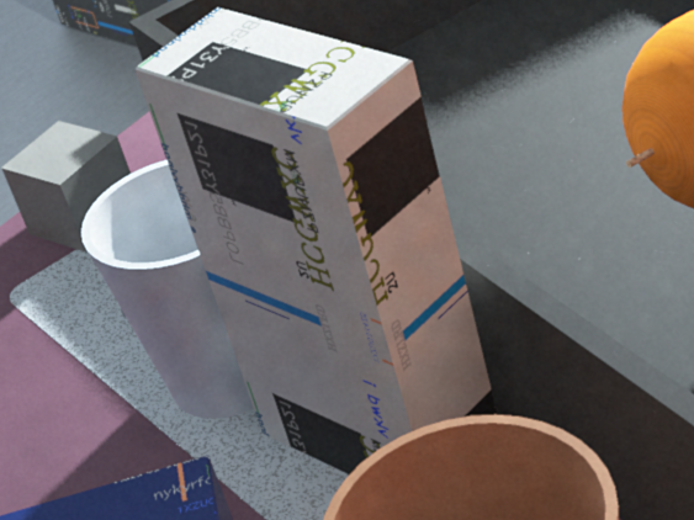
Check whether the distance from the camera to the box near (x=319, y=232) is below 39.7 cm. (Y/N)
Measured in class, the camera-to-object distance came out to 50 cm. N
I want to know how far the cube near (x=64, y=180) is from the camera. The range from the camera to the cube near (x=64, y=180) is 69.4 cm.
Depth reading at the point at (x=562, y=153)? In camera coordinates, the point at (x=562, y=153) has a depth of 68.7 cm.
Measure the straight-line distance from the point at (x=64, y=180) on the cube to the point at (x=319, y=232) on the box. The straight-line distance between the point at (x=64, y=180) on the cube and the point at (x=319, y=232) on the box is 22 cm.
